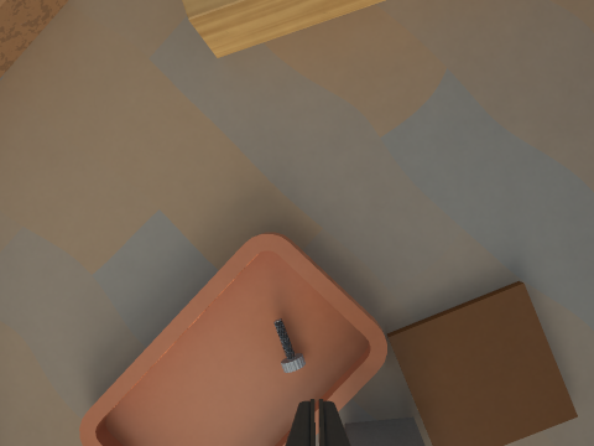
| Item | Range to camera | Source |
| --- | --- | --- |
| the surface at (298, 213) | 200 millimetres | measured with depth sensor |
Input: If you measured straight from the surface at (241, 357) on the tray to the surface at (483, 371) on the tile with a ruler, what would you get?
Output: I get 95 millimetres.
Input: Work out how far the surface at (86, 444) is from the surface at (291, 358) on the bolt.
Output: 86 millimetres
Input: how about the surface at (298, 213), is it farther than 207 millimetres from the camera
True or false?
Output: False.
